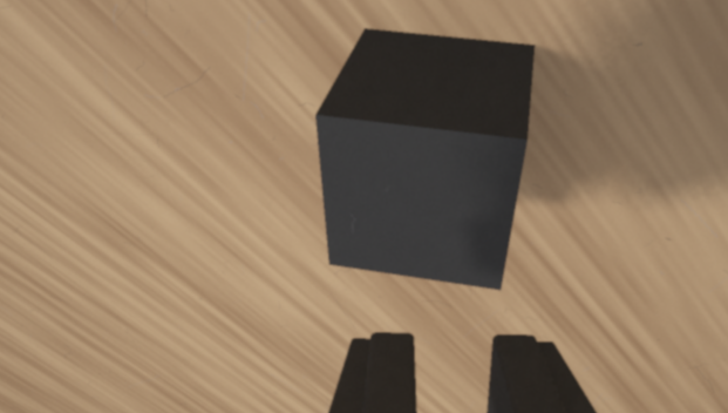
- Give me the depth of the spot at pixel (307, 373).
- Around 27.1 centimetres
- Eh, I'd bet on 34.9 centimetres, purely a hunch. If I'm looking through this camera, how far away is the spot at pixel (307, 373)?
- Around 27.1 centimetres
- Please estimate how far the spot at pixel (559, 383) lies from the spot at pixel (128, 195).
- Around 17.7 centimetres
